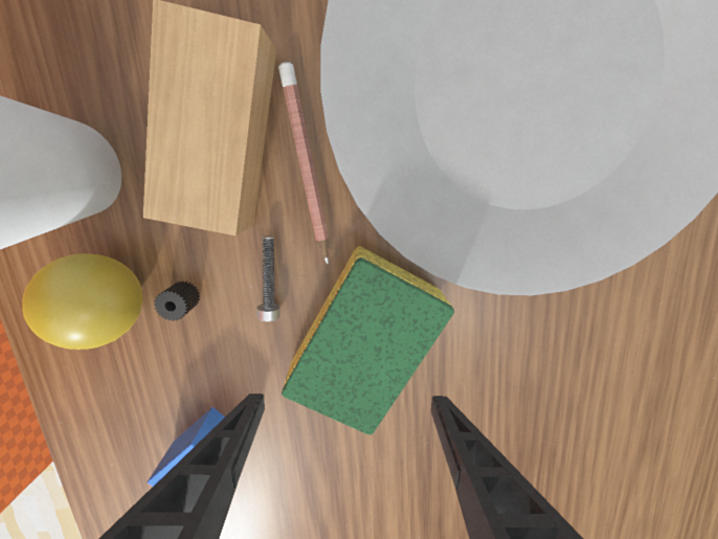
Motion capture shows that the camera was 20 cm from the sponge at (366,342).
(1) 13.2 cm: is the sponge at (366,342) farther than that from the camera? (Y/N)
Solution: Y
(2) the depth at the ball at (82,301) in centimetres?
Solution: 17.5 cm
